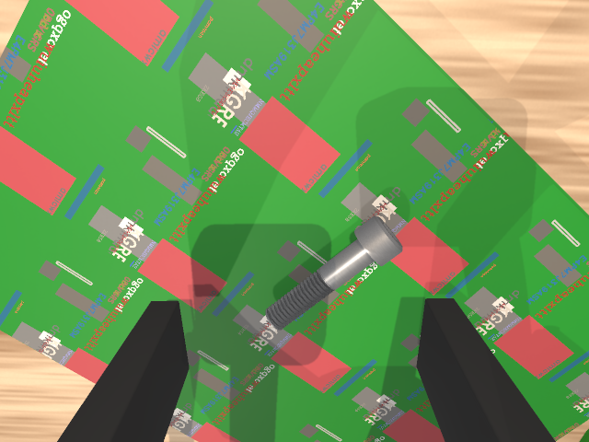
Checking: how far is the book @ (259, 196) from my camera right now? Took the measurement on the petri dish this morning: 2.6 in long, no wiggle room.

about 4.4 in

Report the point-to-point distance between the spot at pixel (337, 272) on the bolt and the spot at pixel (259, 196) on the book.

about 1.2 in

